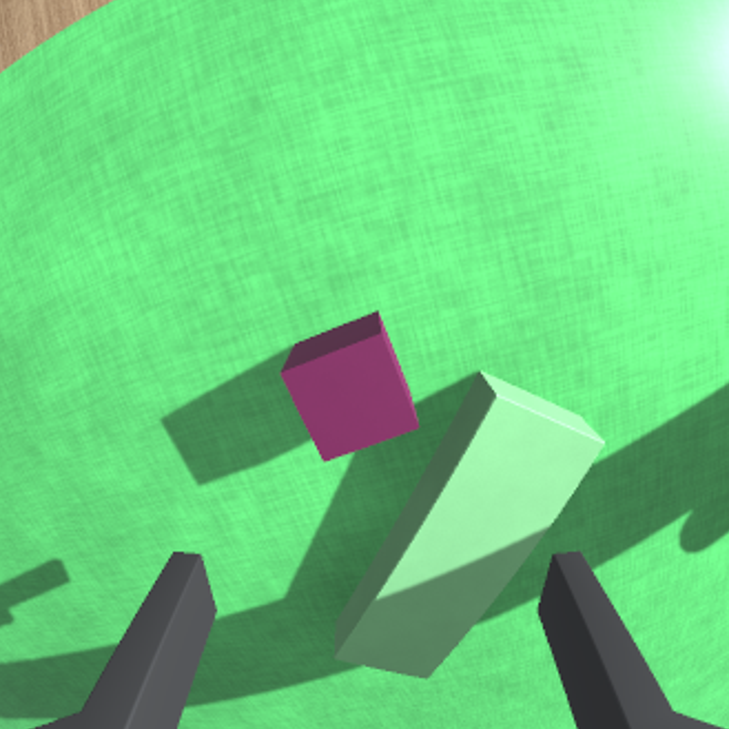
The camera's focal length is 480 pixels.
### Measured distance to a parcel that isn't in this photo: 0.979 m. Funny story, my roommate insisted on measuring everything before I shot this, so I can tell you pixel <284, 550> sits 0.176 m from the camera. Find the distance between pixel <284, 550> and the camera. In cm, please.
The answer is 17.6 centimetres.

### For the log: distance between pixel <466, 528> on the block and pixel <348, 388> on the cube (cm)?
6.4 centimetres

